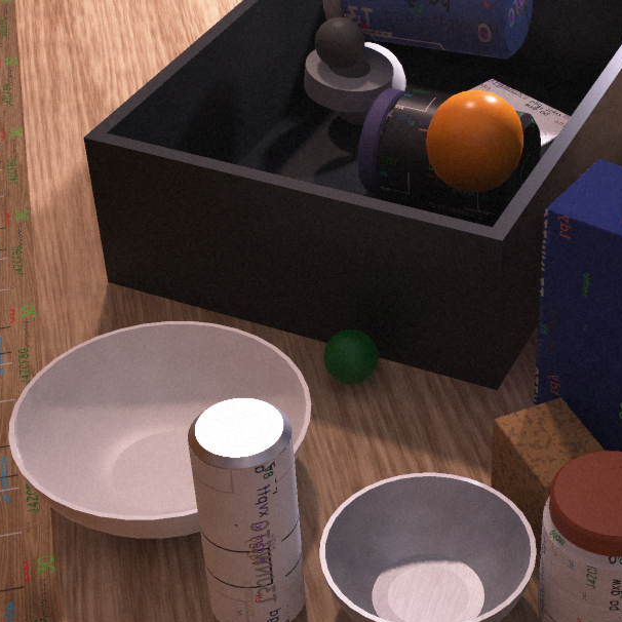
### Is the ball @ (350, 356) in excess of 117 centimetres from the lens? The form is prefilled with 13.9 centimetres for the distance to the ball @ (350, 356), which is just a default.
no

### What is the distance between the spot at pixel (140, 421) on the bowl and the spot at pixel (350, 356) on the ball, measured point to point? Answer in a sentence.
I get 14 centimetres.

